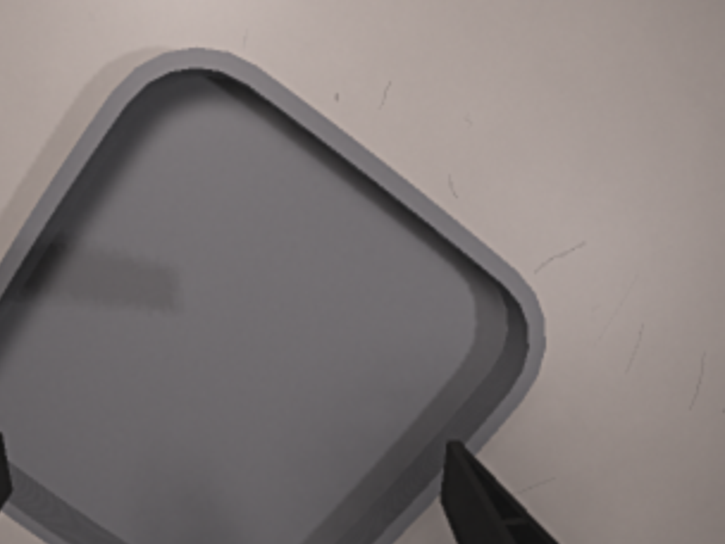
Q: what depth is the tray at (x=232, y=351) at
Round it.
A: 21 cm
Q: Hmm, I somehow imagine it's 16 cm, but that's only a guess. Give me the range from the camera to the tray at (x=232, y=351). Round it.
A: 21 cm
